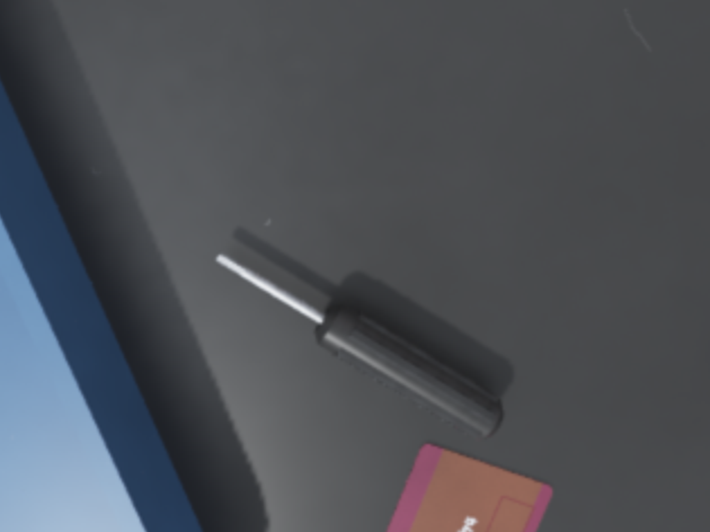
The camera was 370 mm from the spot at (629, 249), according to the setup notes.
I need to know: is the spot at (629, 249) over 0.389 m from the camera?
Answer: no
